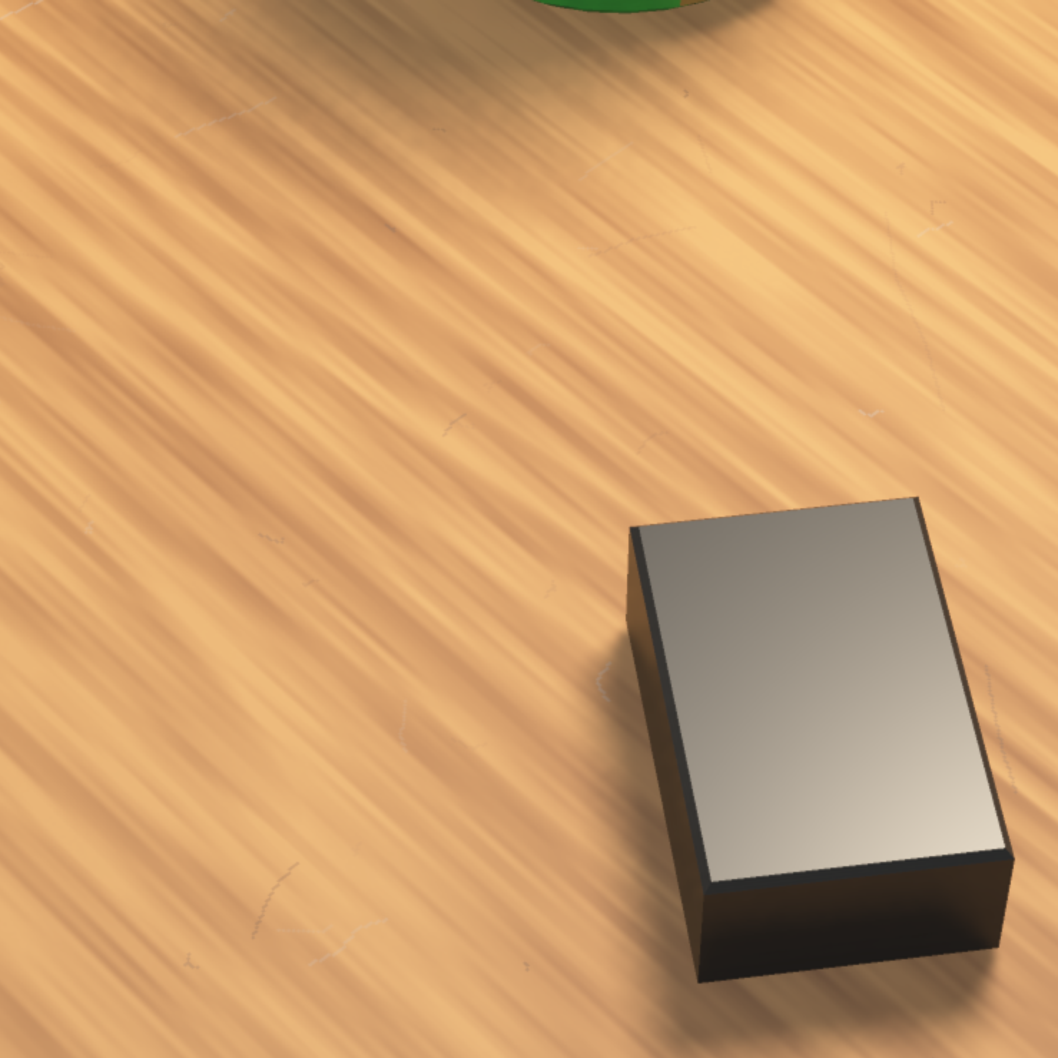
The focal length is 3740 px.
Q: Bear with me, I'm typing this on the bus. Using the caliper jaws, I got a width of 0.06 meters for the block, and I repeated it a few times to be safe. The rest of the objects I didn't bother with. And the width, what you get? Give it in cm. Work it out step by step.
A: Real span: about 6.0 cm (given)
There's nothing to calculate: the width is 6.0 cm.
